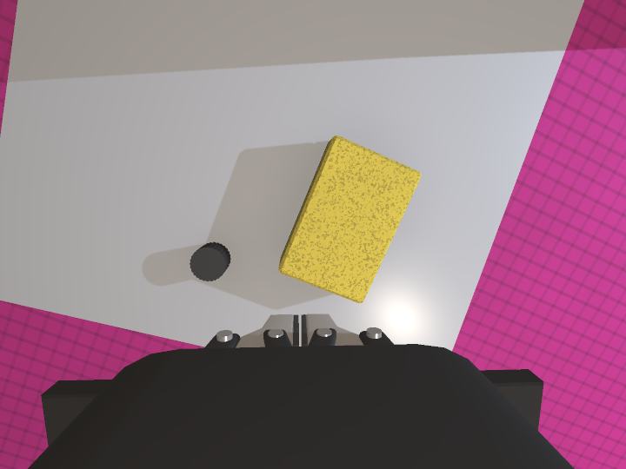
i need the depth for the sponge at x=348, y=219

About 0.216 m.

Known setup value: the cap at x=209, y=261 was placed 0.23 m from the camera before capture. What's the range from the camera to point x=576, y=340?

About 0.278 m.

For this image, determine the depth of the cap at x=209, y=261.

0.23 m.

